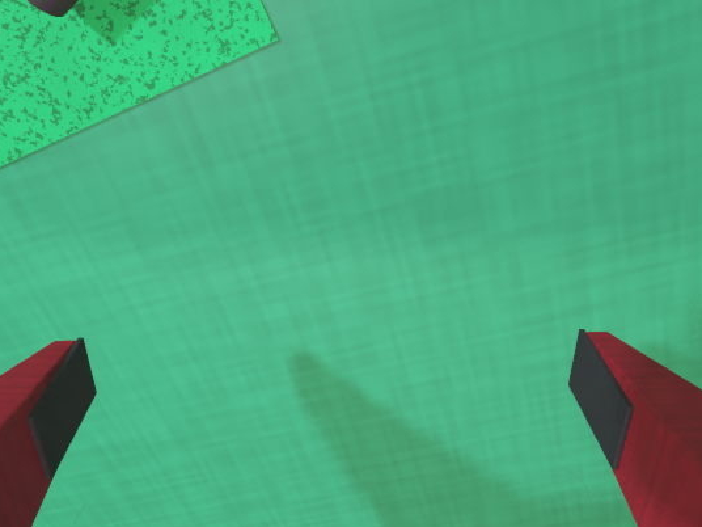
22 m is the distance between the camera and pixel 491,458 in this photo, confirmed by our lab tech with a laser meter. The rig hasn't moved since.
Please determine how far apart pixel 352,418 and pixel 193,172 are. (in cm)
9.9 cm.
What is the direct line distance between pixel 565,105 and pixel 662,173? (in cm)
3.4 cm.
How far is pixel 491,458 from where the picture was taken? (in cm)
22 m can't be right. It looks like about 21.7 cm.
